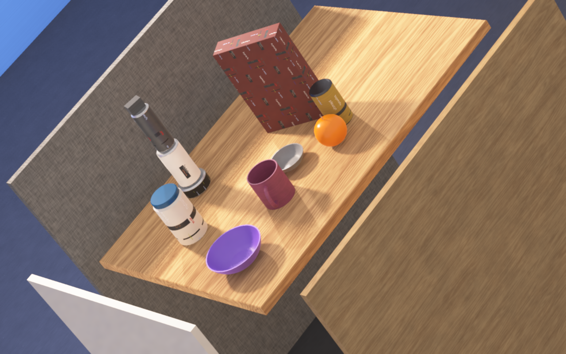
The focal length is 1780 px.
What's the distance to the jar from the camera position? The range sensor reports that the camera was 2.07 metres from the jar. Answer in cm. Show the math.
Depth ~ 207.0 cm (as stated)
No estimate is needed, so the answer is 207.0 cm.
